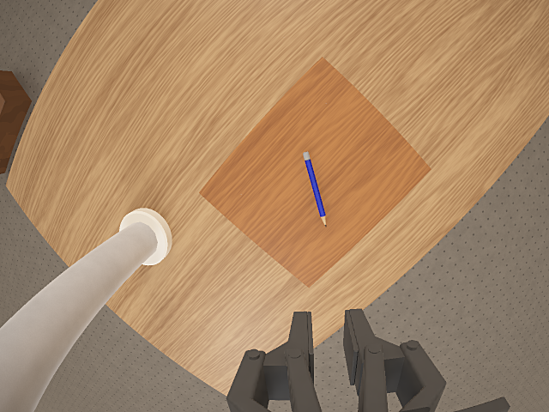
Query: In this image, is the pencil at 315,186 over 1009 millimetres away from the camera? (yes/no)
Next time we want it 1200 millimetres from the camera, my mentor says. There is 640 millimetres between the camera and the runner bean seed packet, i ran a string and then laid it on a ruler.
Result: no
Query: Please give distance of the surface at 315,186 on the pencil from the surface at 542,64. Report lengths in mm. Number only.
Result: 446
